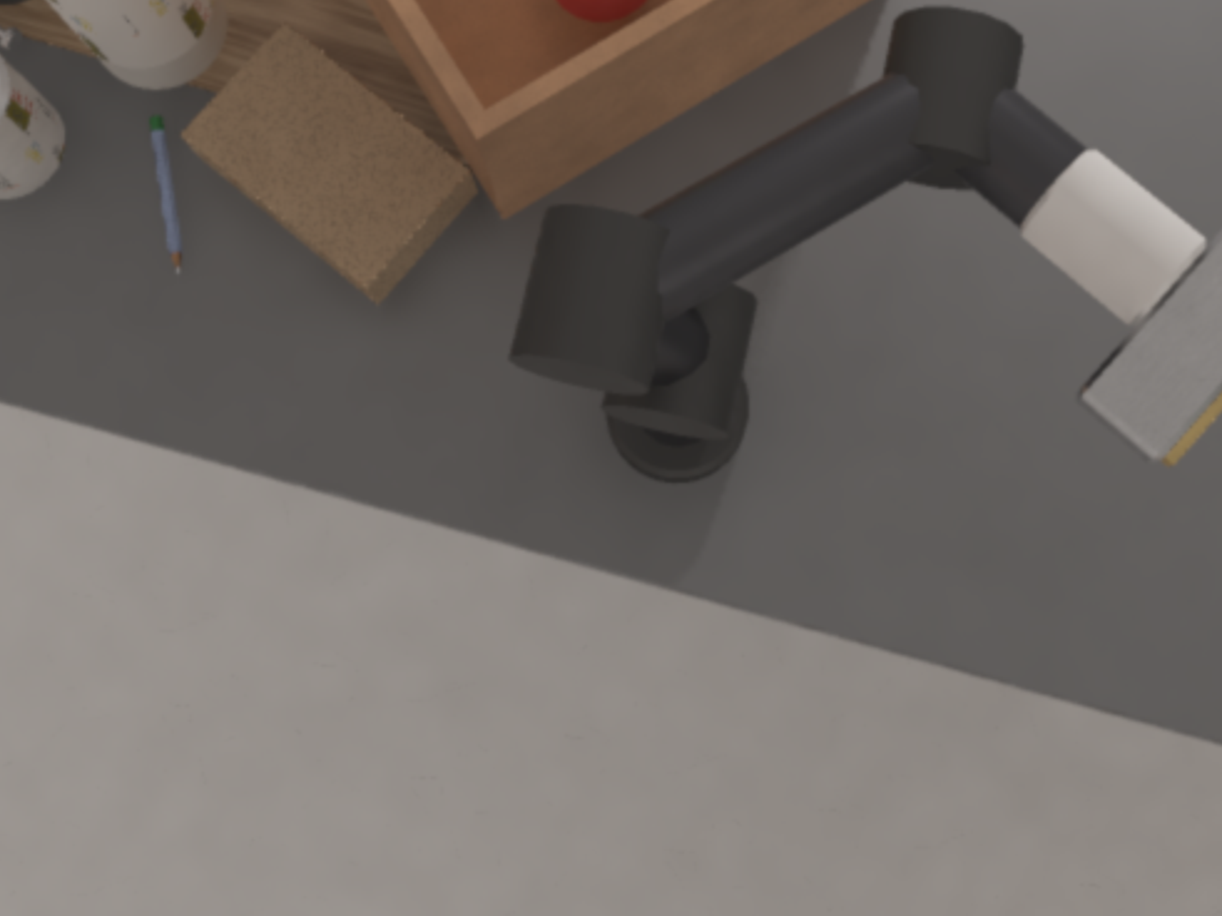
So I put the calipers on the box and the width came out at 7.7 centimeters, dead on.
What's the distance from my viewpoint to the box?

85.7 centimeters

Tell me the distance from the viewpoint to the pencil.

88.9 centimeters

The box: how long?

12.6 centimeters

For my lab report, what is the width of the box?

7.7 centimeters

